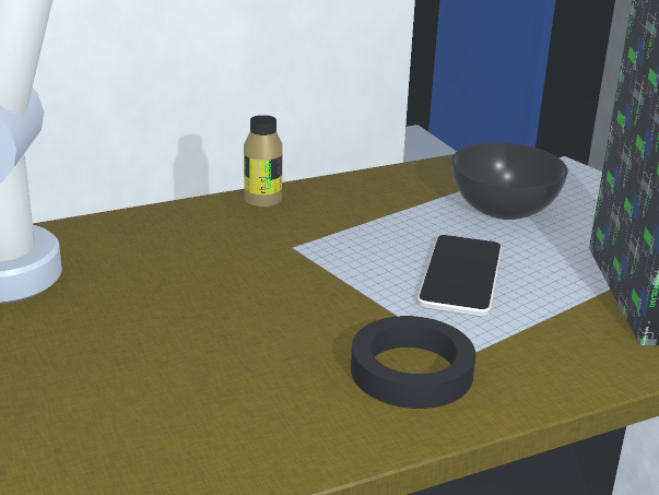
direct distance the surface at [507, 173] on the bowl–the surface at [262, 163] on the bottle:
30.1 cm
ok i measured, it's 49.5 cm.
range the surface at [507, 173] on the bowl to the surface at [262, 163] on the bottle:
49.5 cm
